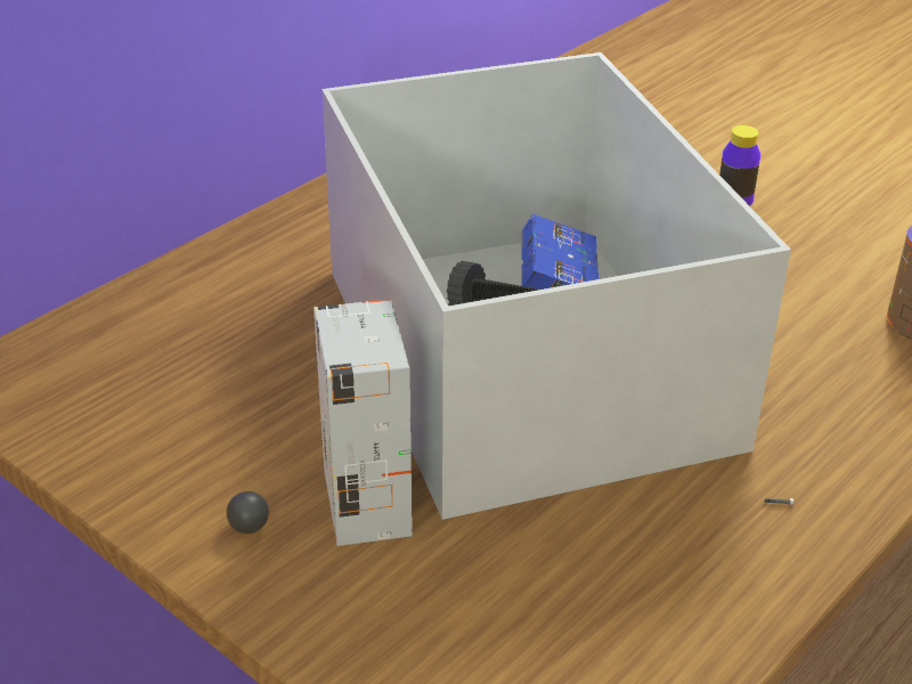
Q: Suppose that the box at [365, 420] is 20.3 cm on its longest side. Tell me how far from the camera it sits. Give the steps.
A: Real size = 20.3 cm (from the question)
Edges: (359, 302), (374, 540)
Size in the image = sqrt((374 - 359)^2 + (540 - 302)^2) = 238 px
Focal length: about 1340 px
Depth = focal length * real size / size in the image = 1340 * 20.3 / 238 = 114.3 cm
